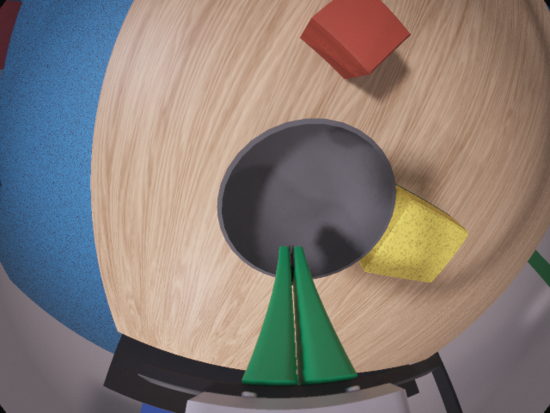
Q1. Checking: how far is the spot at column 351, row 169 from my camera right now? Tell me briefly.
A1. Roughly 149 millimetres.

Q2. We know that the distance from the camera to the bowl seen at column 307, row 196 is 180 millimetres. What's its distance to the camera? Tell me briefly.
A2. 180 millimetres from the camera.

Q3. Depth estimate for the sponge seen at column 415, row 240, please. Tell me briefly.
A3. 162 millimetres from the camera.

